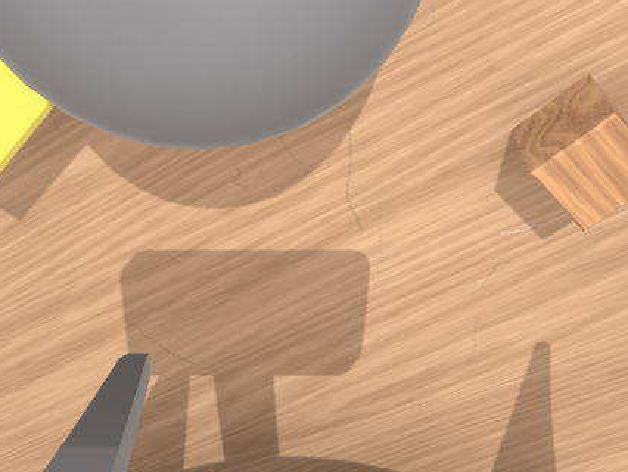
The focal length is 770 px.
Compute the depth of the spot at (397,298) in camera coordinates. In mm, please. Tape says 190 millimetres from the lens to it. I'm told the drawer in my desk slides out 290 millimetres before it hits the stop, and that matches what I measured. 190 millimetres
